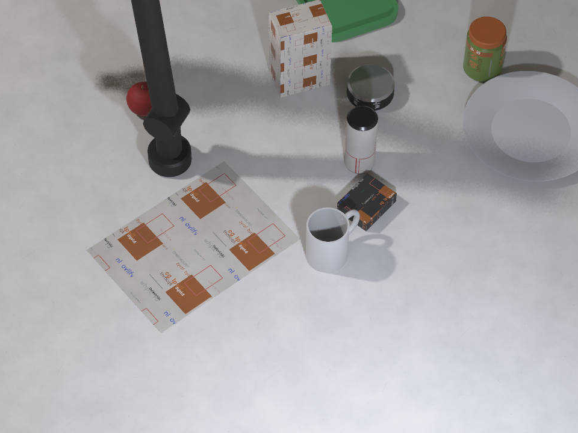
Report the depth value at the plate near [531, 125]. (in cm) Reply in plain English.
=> The z-distance from the camera to the plate near [531, 125] is 337 centimeters.
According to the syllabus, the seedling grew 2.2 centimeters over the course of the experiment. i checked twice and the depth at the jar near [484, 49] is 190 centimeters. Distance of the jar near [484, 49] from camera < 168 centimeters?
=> No
